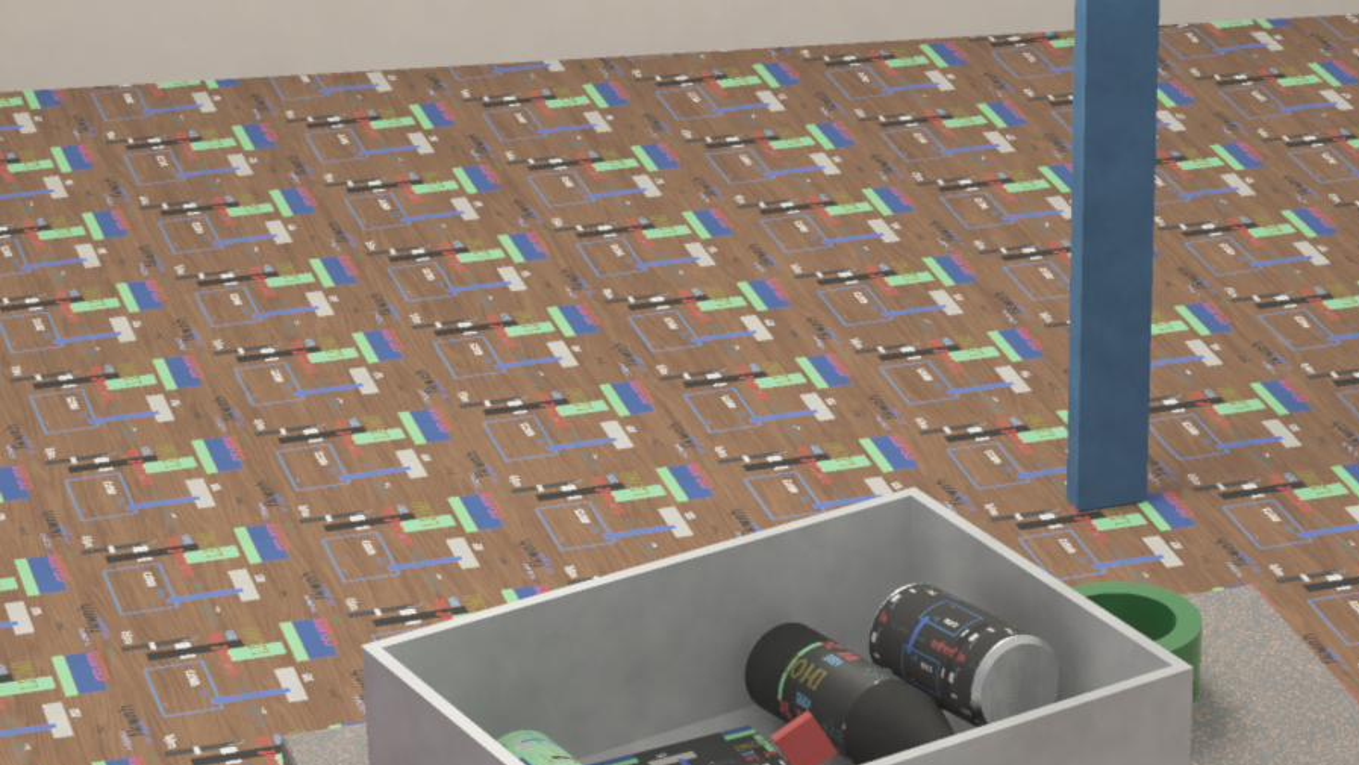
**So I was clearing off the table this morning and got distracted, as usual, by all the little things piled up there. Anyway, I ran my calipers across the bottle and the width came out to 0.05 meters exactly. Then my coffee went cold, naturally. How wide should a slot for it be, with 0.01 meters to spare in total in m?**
0.06 meters

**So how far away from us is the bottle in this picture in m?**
approximately 2.75 meters

